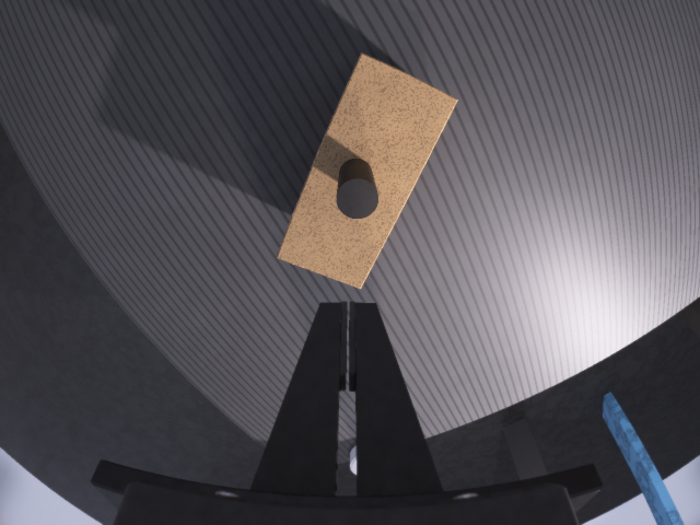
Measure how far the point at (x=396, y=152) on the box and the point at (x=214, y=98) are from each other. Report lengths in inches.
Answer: about 5.7 inches
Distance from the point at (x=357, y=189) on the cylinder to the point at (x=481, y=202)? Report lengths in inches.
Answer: about 6.2 inches
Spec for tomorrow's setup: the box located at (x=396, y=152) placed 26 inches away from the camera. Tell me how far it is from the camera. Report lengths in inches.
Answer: about 7.2 inches
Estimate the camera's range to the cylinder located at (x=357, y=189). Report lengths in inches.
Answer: about 5.8 inches
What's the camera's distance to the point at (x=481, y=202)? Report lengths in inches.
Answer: about 10.6 inches
